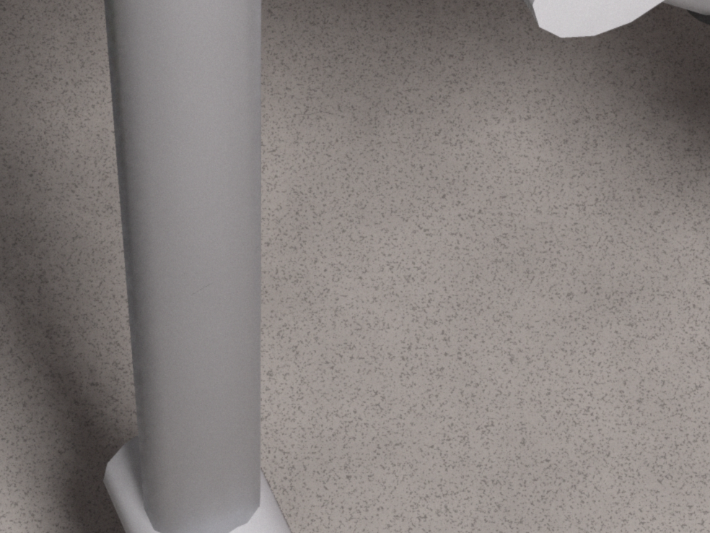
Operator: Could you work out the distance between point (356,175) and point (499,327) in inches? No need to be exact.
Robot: As the crow flies, point (356,175) to point (499,327) is 4 in.
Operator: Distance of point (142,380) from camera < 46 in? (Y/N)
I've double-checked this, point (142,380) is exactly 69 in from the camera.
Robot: N
